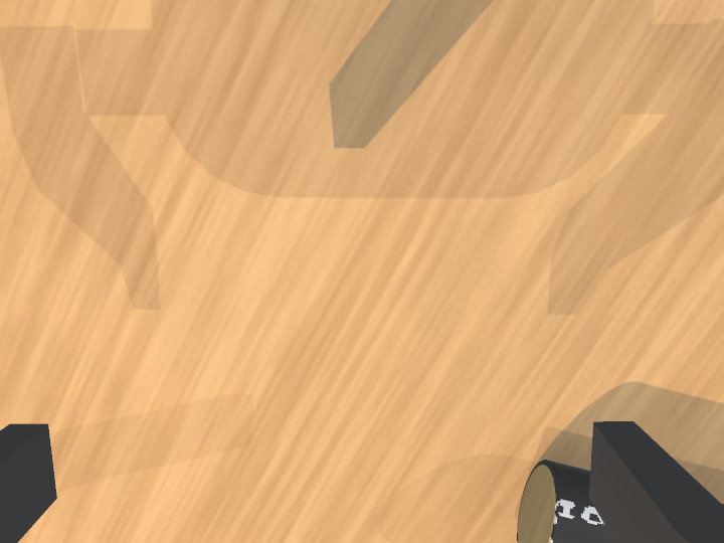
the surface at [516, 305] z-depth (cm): 15.2
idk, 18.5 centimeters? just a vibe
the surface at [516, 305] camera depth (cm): 15.2
